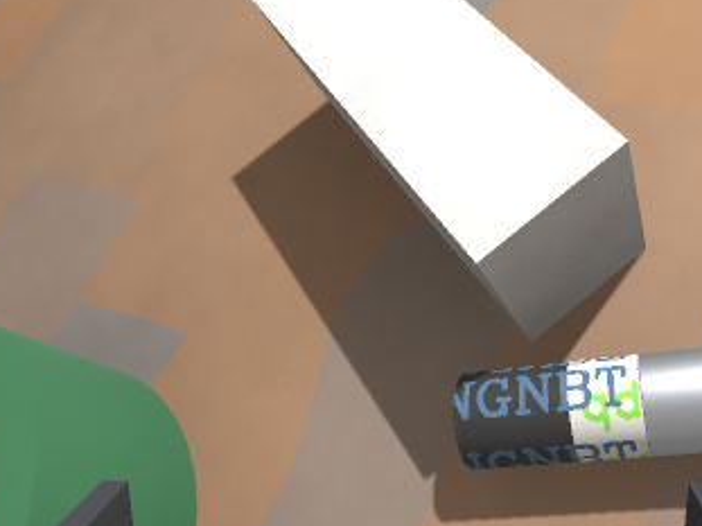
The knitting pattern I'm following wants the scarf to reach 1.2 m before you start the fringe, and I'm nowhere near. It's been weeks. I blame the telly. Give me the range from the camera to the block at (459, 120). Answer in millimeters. approximately 139 millimeters
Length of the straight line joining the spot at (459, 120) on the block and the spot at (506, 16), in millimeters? approximately 88 millimeters
